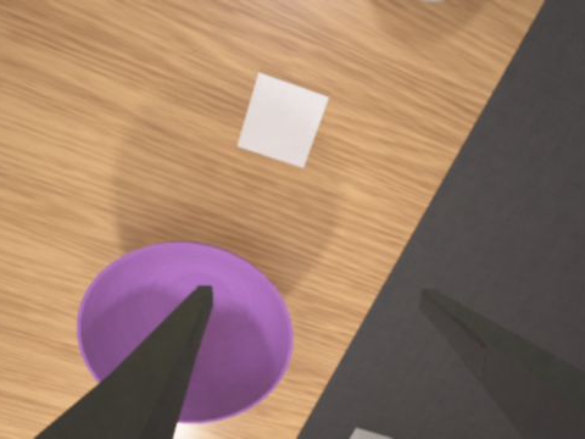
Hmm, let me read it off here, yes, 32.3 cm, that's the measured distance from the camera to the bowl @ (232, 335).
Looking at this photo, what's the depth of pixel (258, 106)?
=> ~26.2 cm
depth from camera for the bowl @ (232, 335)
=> 32.3 cm
